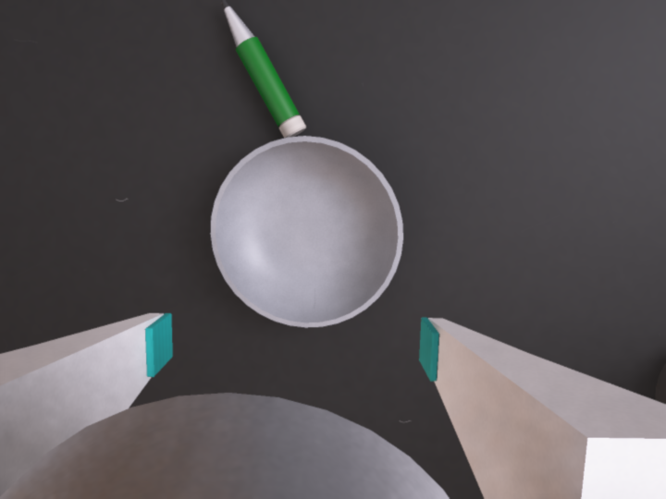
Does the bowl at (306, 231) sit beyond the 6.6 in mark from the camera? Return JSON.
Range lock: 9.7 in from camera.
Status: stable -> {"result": true}
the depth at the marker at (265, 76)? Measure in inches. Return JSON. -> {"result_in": 8.7}
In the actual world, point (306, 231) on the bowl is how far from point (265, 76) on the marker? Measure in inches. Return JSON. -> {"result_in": 3.3}
